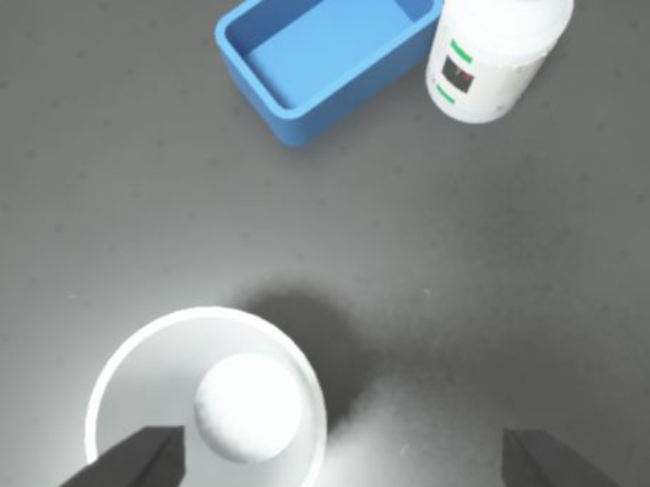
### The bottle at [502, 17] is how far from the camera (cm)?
25.7

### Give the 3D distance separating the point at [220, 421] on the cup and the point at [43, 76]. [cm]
21.5

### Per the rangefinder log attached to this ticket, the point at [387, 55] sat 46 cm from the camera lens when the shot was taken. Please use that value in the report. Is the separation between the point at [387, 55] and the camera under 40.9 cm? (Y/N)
N.

